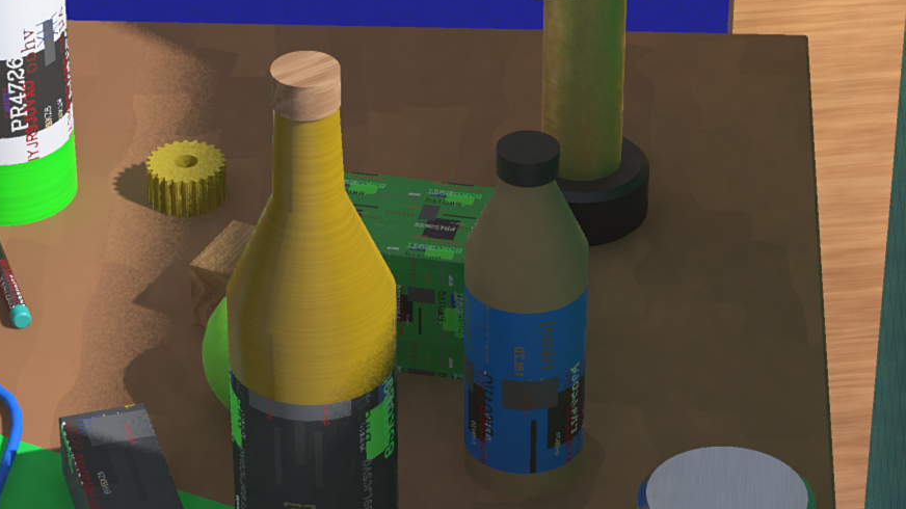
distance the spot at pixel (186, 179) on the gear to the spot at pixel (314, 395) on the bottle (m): 0.41
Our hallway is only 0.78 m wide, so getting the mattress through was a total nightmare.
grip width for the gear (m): 0.04
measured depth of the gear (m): 2.02
